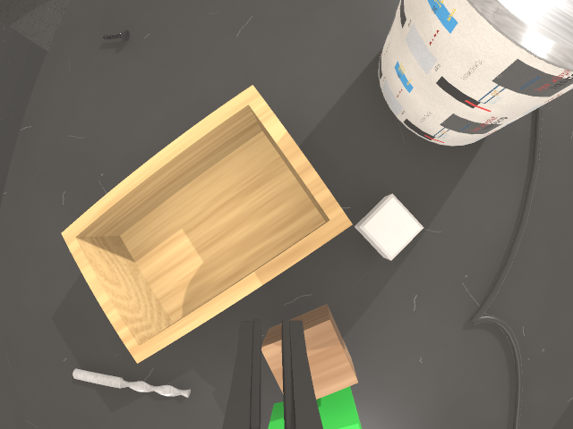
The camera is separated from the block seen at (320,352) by 5.8 inches.
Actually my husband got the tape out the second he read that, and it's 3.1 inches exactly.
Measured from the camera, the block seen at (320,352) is 3.1 inches away.
